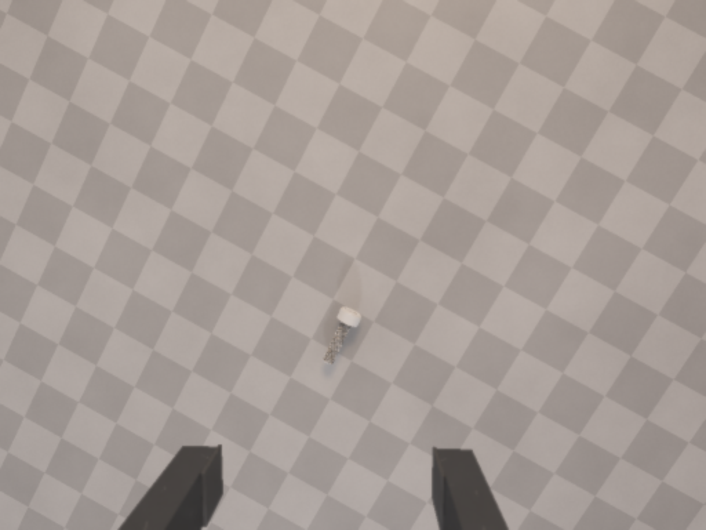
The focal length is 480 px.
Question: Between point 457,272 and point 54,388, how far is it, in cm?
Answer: 19

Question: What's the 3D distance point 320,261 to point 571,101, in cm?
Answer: 12

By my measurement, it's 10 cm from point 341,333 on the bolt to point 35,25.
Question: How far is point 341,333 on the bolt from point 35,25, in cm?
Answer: 10

